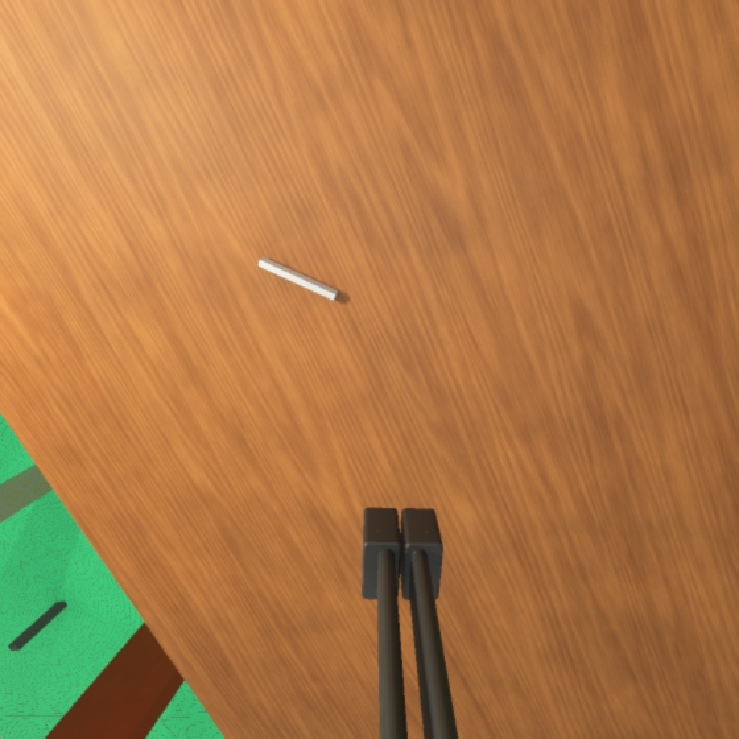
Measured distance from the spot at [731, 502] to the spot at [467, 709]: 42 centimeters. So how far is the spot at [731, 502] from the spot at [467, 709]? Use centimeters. 42 centimeters
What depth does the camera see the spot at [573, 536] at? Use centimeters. about 44.2 centimeters
